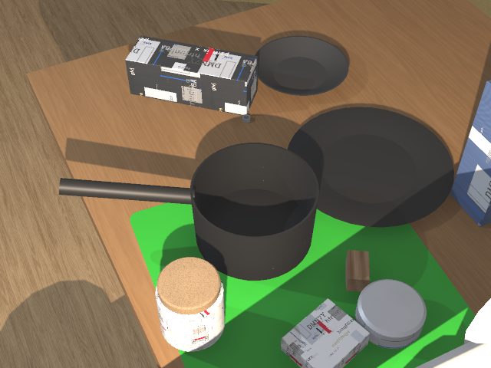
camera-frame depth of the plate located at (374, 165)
The depth is 108.2 cm.
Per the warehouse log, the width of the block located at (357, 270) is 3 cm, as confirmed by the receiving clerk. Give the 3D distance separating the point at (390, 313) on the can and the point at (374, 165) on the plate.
I get 28.4 cm.
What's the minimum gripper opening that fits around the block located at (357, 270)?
It's 3 cm, as stated.
